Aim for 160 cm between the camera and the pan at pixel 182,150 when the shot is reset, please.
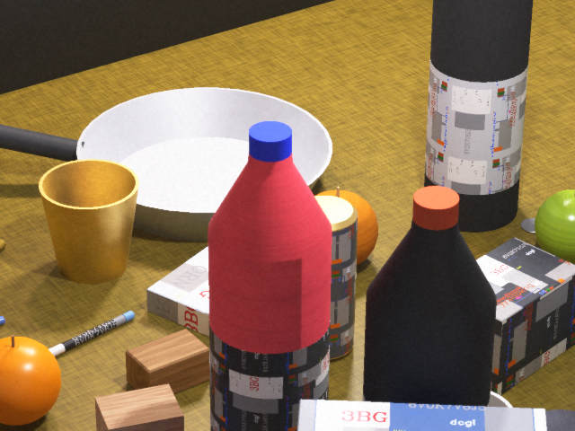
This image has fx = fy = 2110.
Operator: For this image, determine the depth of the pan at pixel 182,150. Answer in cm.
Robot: 206
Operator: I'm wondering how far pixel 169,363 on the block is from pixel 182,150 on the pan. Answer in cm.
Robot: 40
